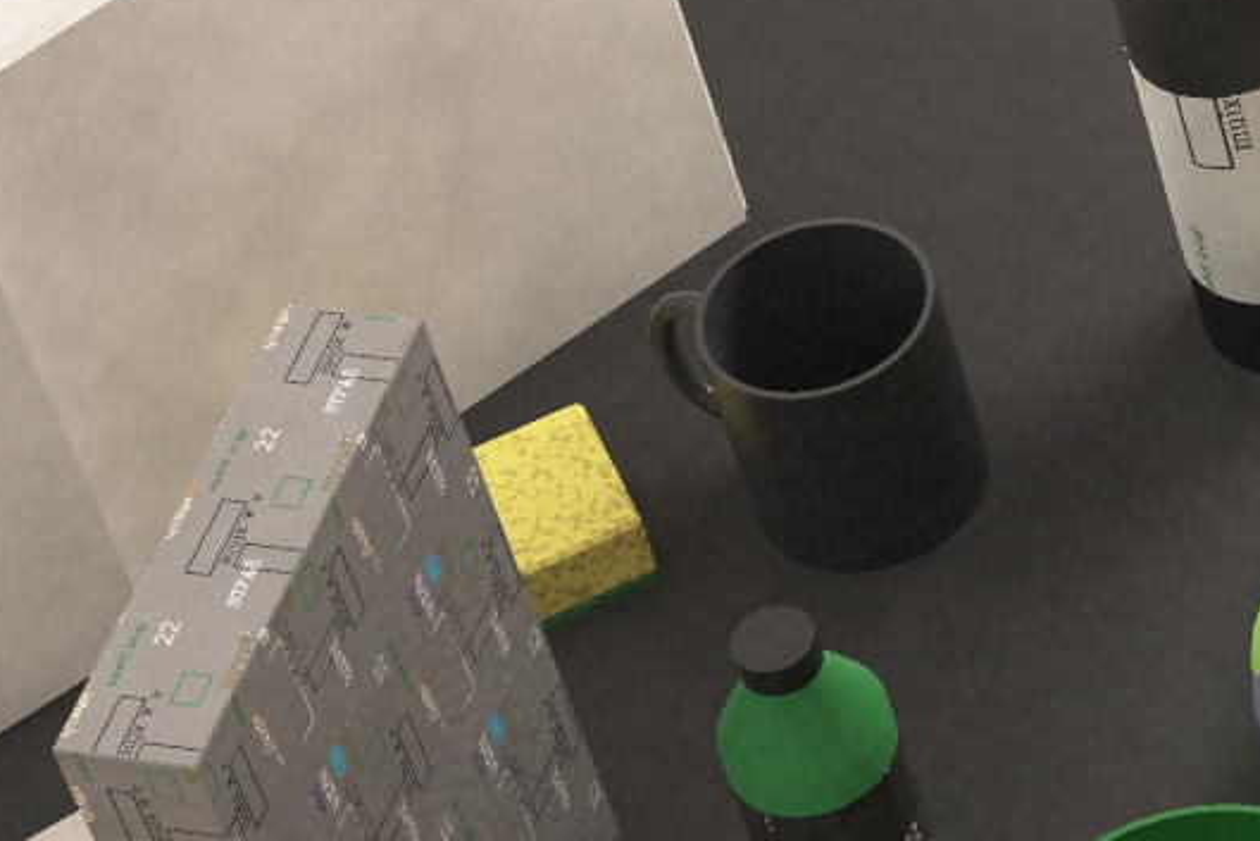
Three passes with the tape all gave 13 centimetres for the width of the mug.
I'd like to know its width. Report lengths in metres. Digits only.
0.13

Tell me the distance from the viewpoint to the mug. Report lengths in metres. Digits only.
3.69

